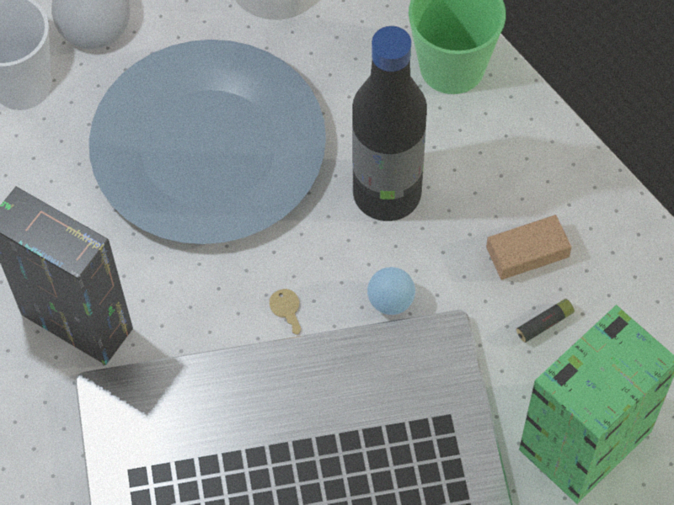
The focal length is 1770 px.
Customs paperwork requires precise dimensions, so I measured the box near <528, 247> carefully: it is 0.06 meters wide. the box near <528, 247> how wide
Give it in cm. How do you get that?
True size = 6.0 cm (from the question)
Answer: 6.0 cm
